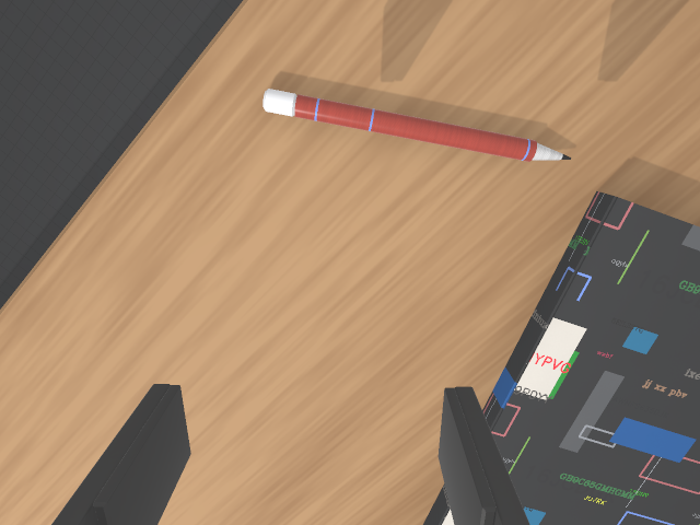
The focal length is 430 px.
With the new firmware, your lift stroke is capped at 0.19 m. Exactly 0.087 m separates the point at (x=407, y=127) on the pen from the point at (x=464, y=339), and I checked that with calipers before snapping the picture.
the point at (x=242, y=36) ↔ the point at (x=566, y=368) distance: 0.166 m.
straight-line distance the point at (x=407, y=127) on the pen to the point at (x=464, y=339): 0.087 m.
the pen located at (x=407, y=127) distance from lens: 0.142 m.
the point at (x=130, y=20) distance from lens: 0.779 m.
